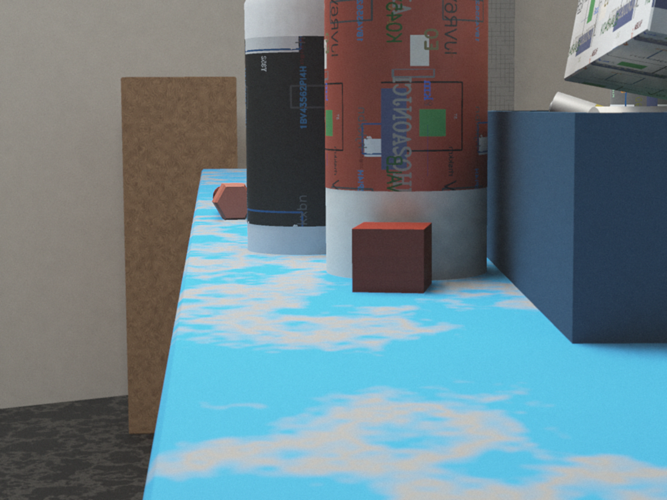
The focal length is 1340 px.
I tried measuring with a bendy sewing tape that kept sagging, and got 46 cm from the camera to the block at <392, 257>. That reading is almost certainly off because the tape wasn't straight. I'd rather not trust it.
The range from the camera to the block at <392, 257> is 55.8 cm.
